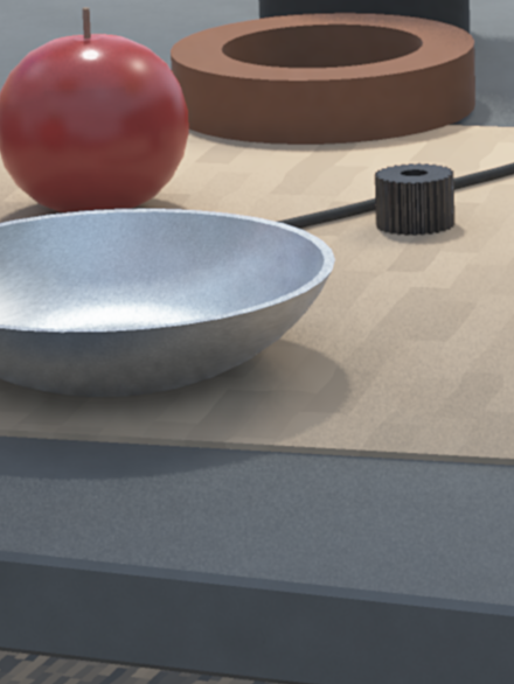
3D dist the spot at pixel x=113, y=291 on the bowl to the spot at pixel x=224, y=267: 35mm
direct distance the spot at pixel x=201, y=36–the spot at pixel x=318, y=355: 342mm
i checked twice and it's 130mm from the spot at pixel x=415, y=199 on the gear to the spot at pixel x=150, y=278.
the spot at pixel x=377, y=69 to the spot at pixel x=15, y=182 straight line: 178mm
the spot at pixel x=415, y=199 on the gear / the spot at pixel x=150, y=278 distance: 130mm
